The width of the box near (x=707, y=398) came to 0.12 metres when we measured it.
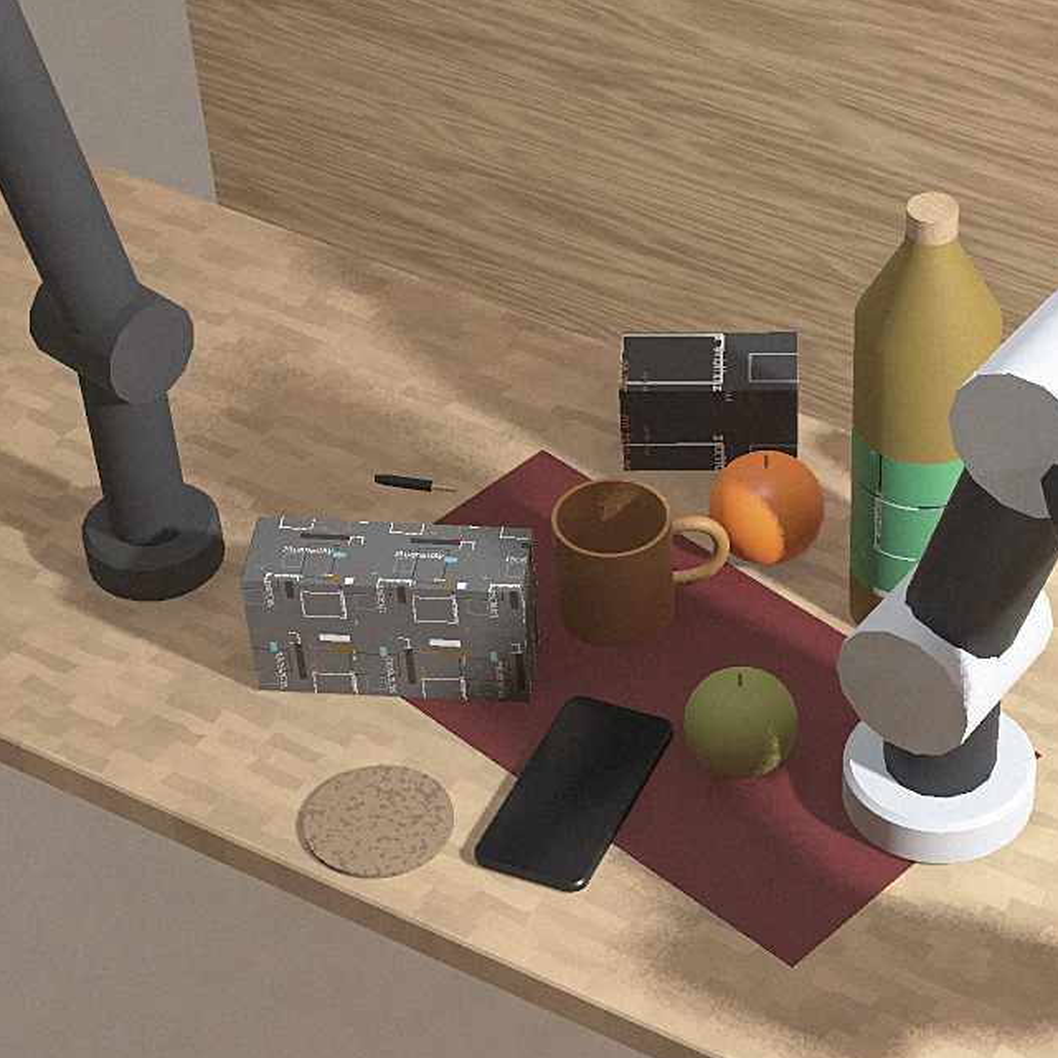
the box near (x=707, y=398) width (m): 0.12
